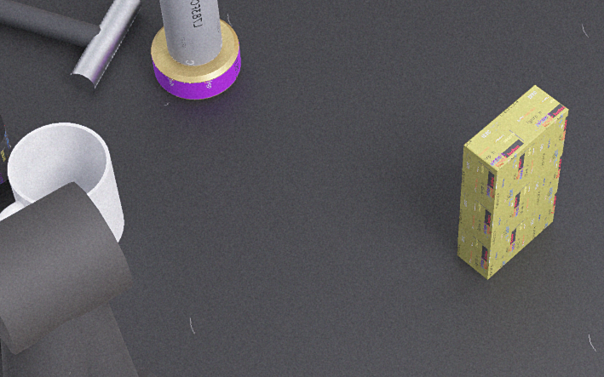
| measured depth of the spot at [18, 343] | 1.2 m |
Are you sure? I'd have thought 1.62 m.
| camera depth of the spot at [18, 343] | 1.2 m |
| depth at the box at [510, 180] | 1.47 m |
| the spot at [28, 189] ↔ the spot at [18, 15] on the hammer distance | 0.22 m |
